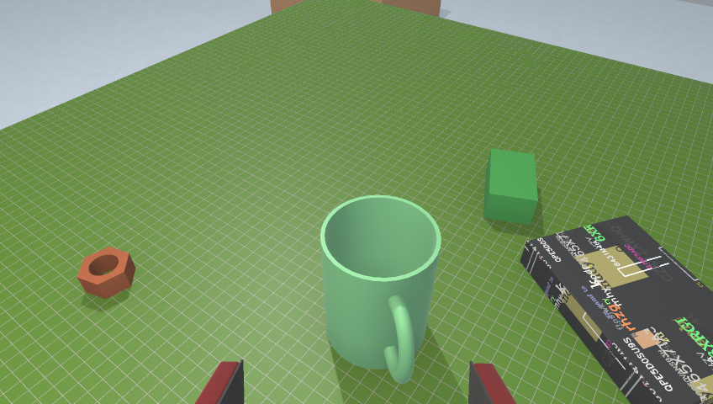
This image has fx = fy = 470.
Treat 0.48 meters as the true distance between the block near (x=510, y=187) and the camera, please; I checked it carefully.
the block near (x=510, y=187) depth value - 0.48 meters
